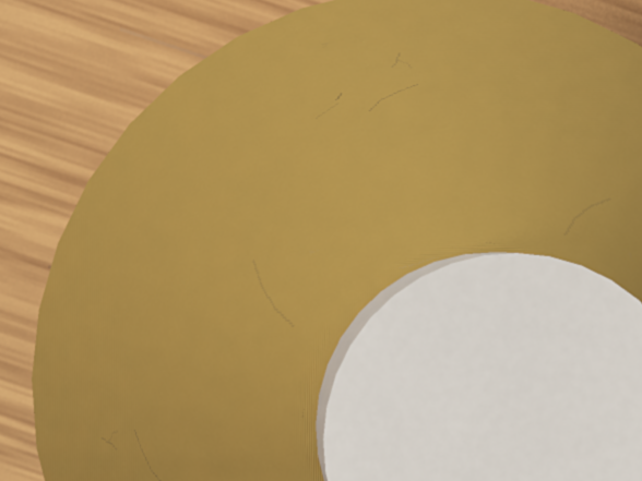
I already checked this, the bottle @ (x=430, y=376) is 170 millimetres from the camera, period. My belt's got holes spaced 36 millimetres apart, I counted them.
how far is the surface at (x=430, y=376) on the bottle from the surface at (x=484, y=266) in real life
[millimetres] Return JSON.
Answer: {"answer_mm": 8}
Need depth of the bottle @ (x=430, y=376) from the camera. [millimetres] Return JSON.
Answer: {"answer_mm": 170}
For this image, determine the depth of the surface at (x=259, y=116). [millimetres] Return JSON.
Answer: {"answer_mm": 222}
